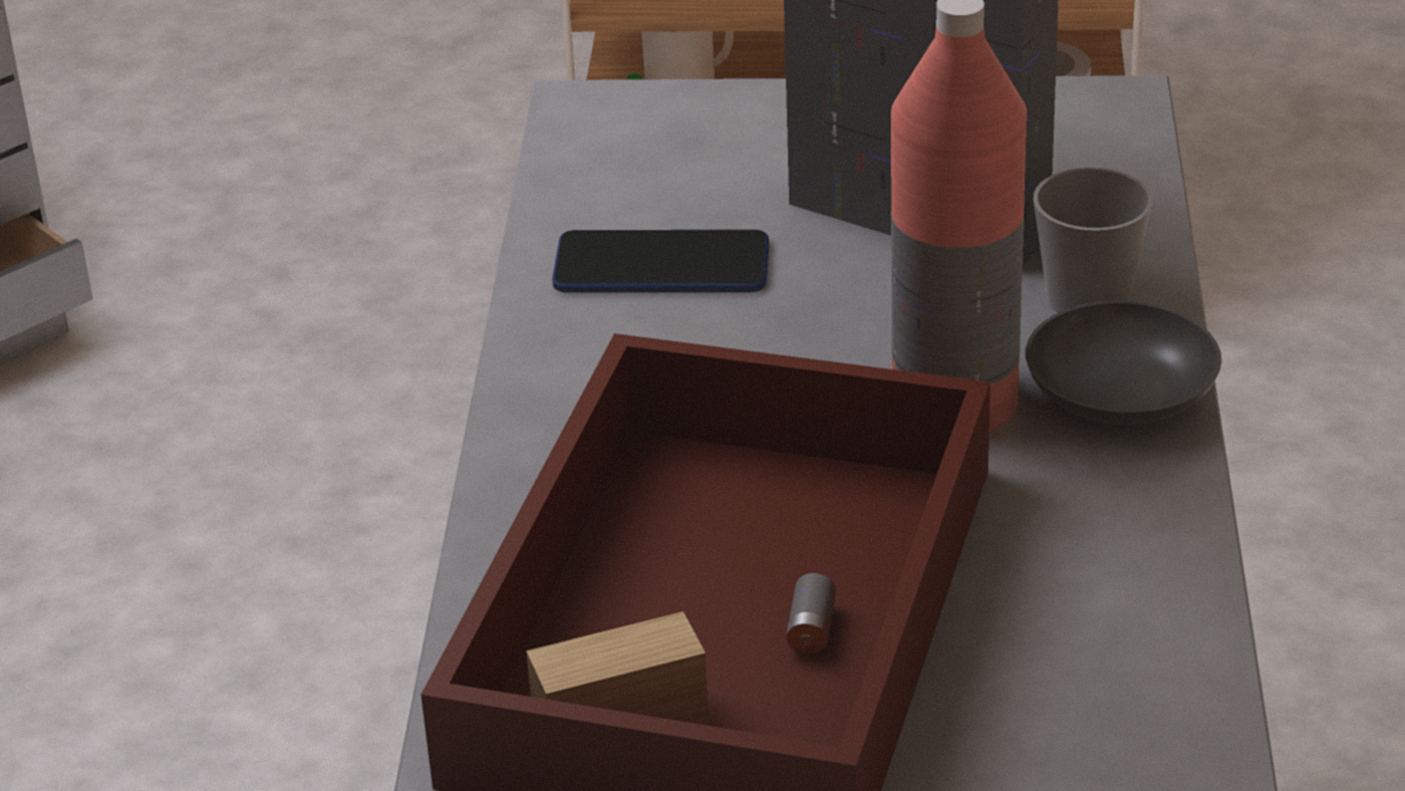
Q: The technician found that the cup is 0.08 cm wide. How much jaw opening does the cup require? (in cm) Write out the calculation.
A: 0.08 cm can't be right, so I'll go by the picture.
Depth ≈ 209.9 cm
Opposite edges: (1039, 244), (1145, 229)
Apparent span = √((1145 - 1039)² + (244 - 229)²) = 107 px
Focal length ≈ 2960 px
Physical span = depth · apparent span / focal length = 209.9 · 107 / 2960 = 7.6 cm
